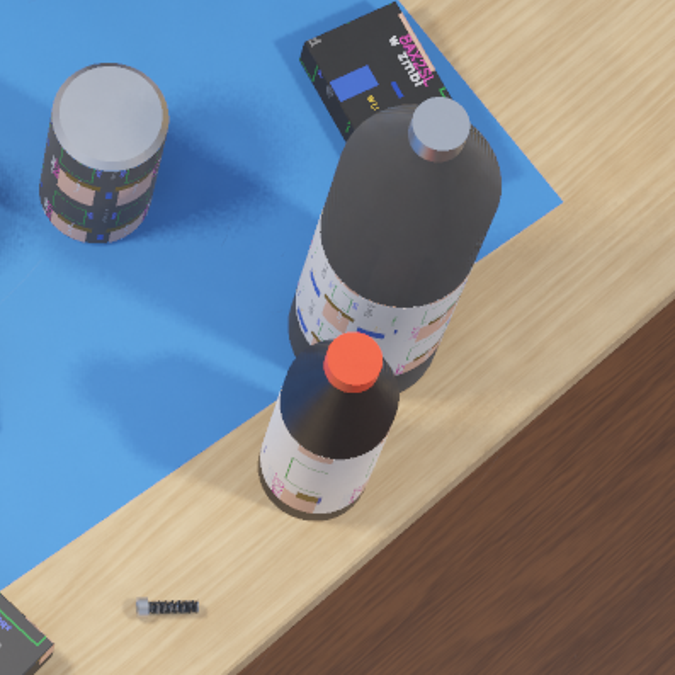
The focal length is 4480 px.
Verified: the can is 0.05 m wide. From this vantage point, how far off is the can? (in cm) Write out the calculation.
Actual size ≈ 5.0 cm (from the question)
Edges: (47, 142), (159, 164)
Size in the image = √((159 − 47)² + (164 − 142)²) = 114 px
Distance = focal length × actual size / size in the image = 4480 × 5.0 / 114 = 196.5 cm
